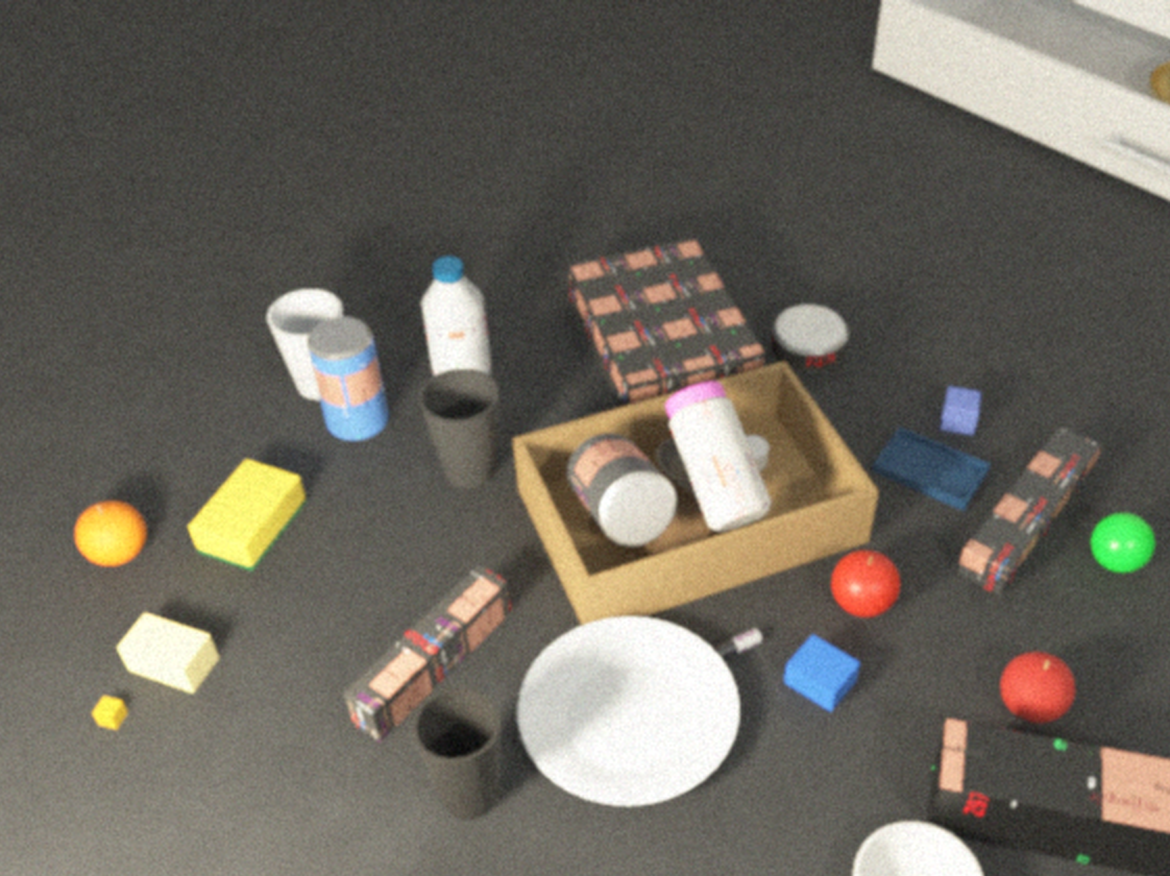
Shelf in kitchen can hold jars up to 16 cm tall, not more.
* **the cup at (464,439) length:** 12 cm
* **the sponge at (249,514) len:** 10 cm
